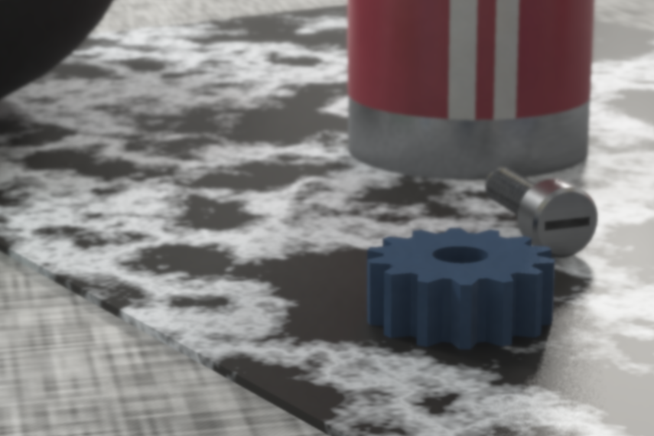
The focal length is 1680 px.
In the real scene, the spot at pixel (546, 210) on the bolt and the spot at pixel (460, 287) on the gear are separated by 5 centimetres, point to point.
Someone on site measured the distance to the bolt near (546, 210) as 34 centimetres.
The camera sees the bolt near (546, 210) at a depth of 34 centimetres.
